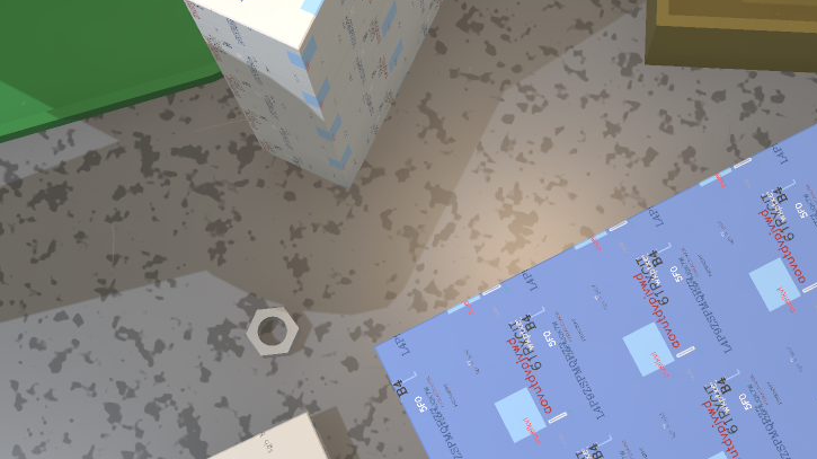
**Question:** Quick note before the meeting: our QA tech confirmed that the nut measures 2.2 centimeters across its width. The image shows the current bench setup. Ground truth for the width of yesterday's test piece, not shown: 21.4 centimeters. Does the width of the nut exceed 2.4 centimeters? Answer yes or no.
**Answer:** No.

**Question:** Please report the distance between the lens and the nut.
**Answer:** Depth: 87.6 centimeters.

